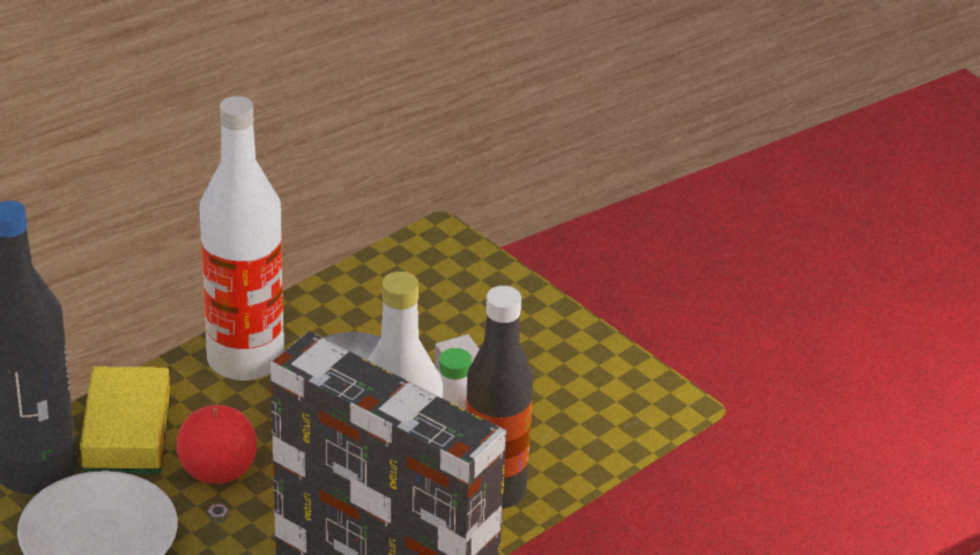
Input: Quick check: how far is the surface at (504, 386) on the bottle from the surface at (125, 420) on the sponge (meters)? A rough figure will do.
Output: 0.4m.
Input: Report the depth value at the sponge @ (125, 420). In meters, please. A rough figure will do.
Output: 2.3m.
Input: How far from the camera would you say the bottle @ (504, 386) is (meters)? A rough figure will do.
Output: 2.2m.
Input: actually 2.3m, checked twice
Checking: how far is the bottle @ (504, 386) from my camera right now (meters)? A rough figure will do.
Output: 2.3m.
